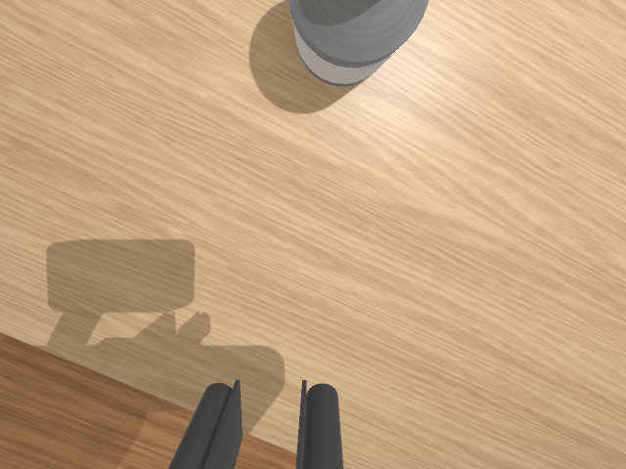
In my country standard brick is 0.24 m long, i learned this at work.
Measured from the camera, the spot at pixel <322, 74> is 0.245 m away.
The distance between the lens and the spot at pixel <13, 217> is 0.3 m.
